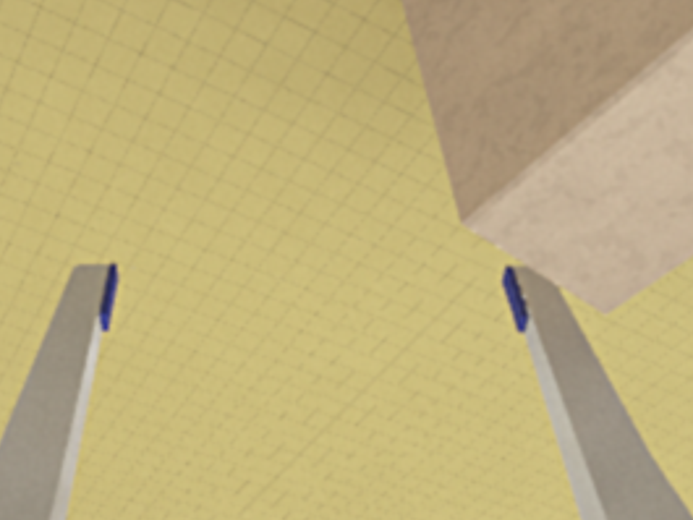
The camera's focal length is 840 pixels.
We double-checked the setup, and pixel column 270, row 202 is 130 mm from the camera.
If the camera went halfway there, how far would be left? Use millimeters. 65 mm
